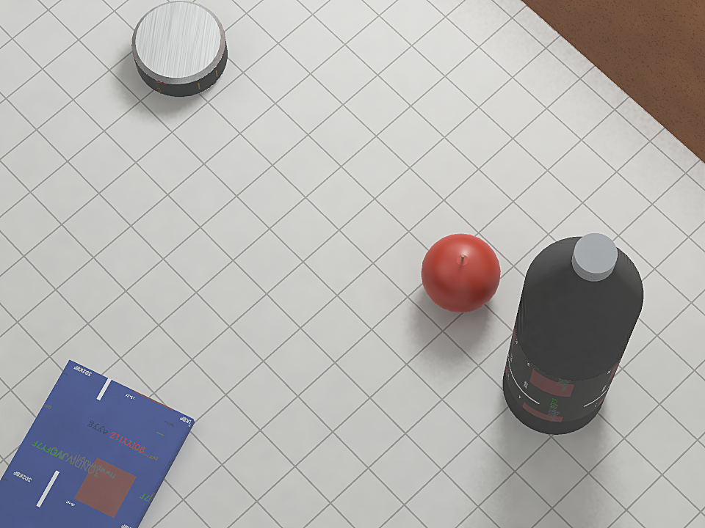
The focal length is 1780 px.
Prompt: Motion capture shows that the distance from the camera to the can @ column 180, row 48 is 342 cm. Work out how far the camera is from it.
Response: The camera is 342 cm from the can @ column 180, row 48.

